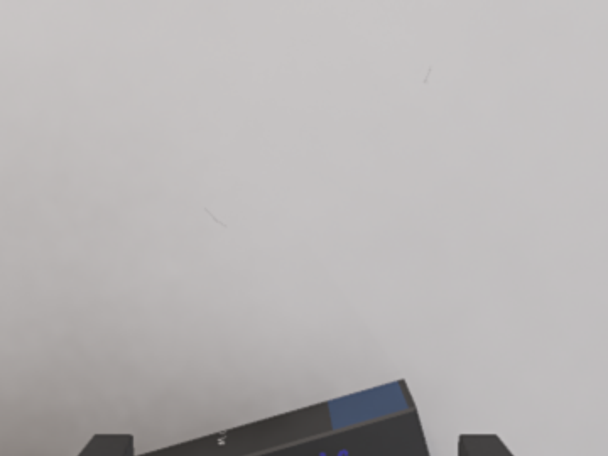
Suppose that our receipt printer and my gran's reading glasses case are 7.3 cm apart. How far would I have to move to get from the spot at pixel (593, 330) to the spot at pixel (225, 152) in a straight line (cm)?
11.7
